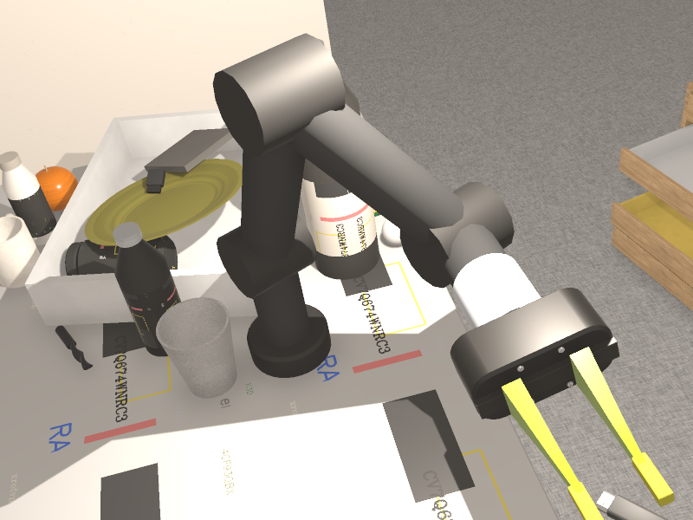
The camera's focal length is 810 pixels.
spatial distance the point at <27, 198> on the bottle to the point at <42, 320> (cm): 19
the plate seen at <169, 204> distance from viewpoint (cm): 113
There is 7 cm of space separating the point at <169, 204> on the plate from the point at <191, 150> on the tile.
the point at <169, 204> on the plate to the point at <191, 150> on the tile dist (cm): 7
